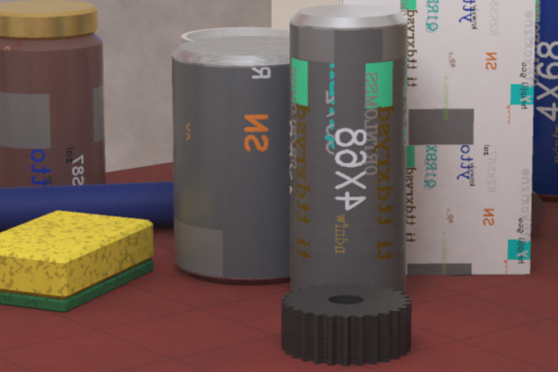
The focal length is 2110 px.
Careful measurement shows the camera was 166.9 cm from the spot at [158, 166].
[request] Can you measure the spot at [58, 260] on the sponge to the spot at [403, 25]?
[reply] Approximately 24.6 cm
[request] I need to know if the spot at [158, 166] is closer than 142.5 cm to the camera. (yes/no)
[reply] No
